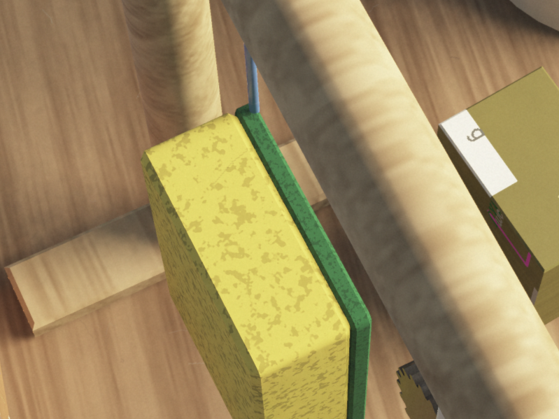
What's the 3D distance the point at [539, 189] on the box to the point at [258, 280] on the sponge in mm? 217
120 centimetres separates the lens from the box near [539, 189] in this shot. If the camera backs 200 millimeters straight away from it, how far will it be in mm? 1400
